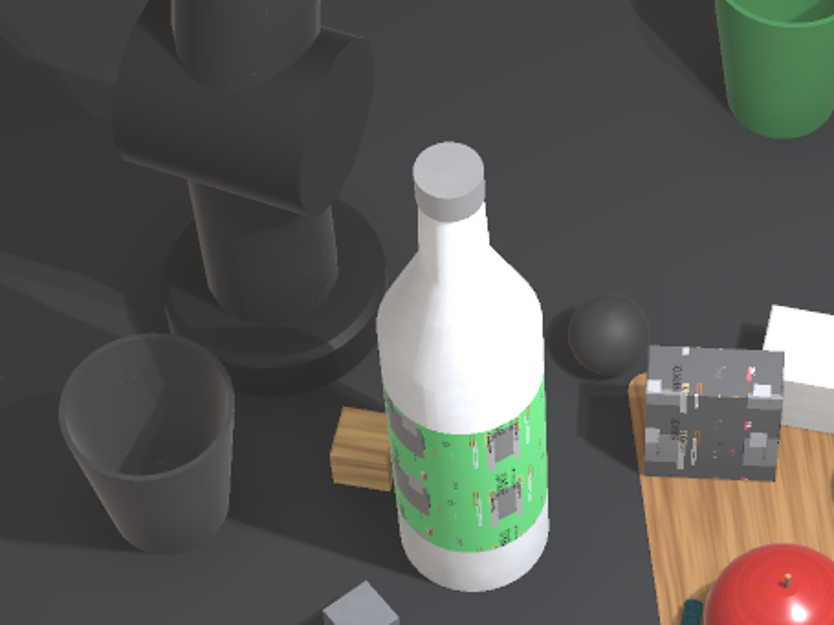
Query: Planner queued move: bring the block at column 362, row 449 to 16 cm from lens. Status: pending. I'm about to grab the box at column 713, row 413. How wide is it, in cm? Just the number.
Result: 7
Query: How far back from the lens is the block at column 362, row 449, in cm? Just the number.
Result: 150
